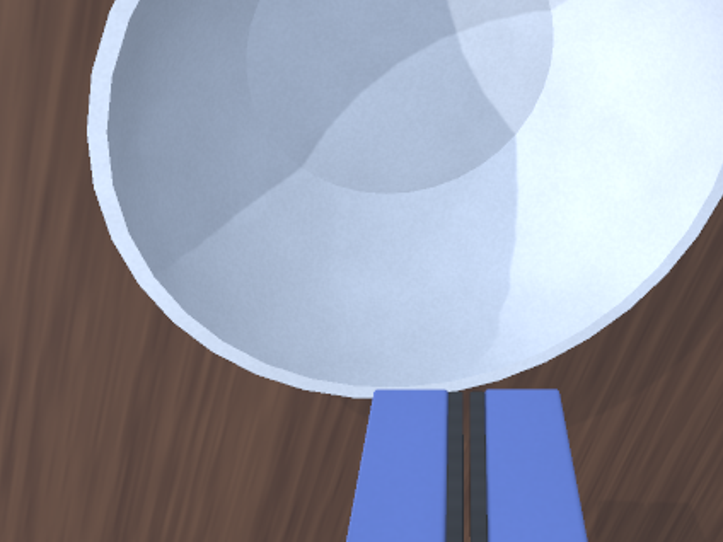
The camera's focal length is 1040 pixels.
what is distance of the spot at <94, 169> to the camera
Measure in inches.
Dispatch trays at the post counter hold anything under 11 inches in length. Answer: 6.8
